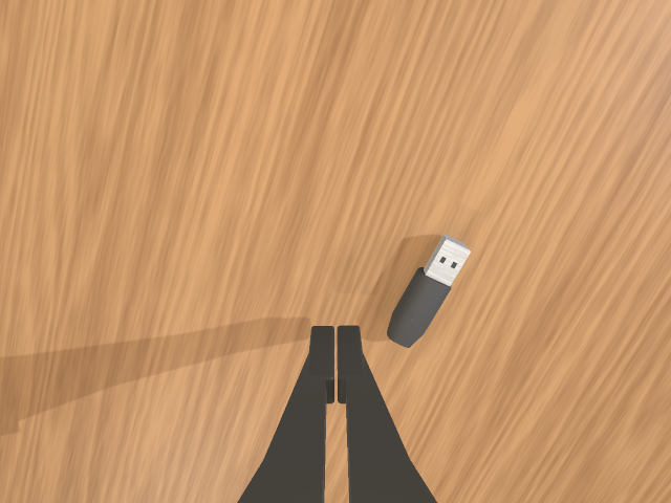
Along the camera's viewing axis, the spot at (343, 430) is 16.1 cm out.
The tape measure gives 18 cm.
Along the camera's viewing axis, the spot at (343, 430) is 18 cm out.
